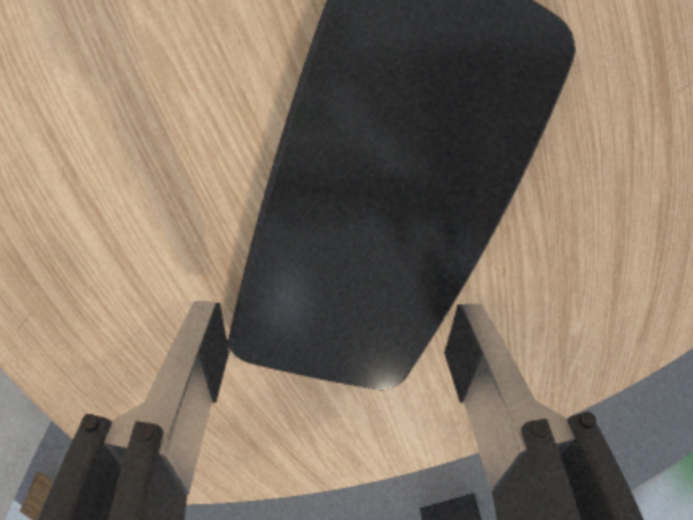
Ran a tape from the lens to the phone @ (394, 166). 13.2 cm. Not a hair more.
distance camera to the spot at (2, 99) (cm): 10.8
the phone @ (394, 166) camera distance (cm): 13.2
